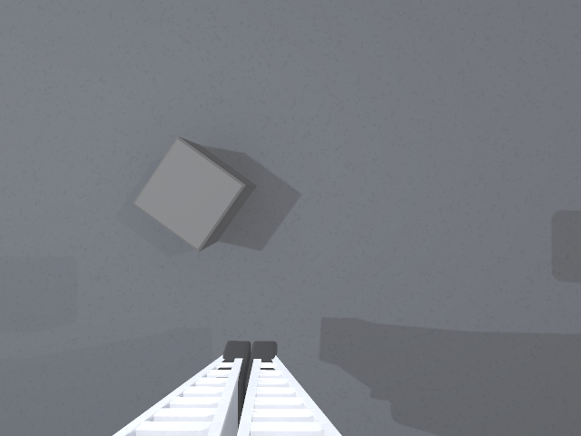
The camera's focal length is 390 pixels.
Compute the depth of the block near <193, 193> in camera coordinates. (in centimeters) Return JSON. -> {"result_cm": 14.4}
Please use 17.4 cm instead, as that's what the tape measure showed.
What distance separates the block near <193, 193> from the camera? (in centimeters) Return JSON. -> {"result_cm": 17.4}
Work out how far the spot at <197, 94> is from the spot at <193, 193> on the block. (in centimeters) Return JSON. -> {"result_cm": 6.4}
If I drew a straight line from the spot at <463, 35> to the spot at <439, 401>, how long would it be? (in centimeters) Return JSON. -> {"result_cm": 19.1}
